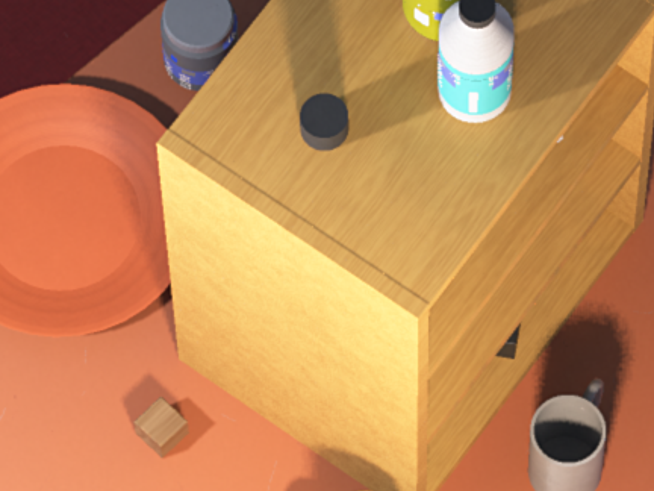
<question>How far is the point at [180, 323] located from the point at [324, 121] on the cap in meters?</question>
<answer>0.46 meters</answer>
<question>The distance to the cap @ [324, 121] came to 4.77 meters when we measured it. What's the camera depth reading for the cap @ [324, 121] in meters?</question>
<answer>4.77 meters</answer>
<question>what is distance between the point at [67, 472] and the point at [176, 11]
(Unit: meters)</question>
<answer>0.43 meters</answer>
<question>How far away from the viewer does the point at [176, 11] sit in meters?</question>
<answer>5.29 meters</answer>
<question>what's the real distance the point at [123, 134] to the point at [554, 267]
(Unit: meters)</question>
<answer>0.47 meters</answer>
